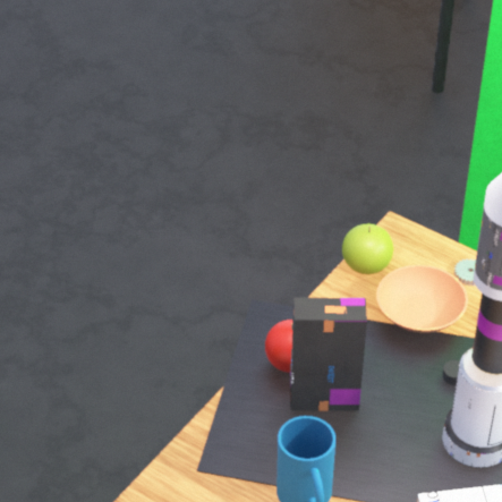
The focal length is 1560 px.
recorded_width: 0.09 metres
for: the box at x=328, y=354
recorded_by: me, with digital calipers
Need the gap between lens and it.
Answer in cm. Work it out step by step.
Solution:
True size ≈ 9.0 cm (given)
Edges: (292, 353), (363, 354)
Size in the image = √((363 − 292)² + (354 − 353)²) = 71 px
Depth = focal length × true size ÷ size in the image = 1560 × 9.0 ÷ 71 = 197.7 cm
